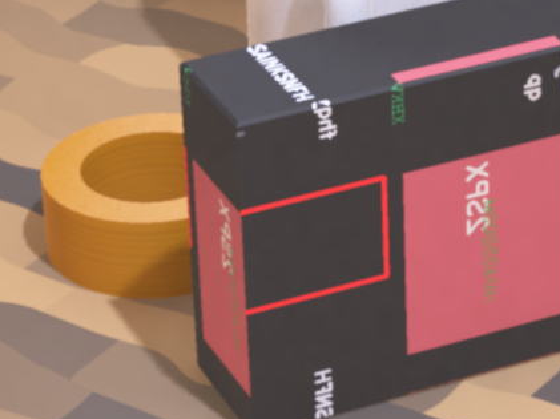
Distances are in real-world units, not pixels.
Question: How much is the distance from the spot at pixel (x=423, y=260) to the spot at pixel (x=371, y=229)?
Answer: 1.5 centimeters

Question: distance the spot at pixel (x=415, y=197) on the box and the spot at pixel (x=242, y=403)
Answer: 5.5 centimeters

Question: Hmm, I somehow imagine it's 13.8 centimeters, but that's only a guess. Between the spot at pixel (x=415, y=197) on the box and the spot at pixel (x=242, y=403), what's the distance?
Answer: 5.5 centimeters

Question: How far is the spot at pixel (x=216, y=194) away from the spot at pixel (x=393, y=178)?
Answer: 3.5 centimeters

